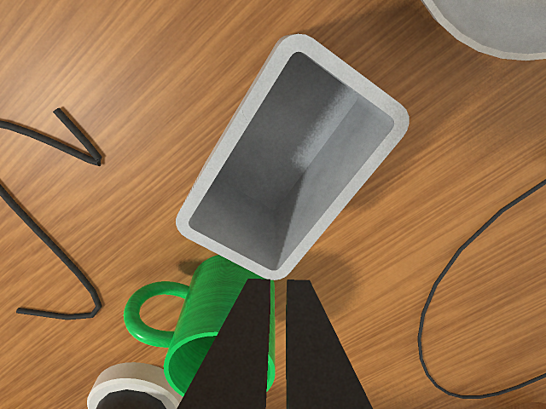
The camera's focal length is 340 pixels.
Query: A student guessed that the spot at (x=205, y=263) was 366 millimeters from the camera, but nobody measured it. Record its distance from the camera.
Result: 269 millimeters.
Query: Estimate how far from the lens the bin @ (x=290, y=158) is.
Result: 233 millimeters.
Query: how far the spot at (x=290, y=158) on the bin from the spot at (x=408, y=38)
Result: 101 millimeters.
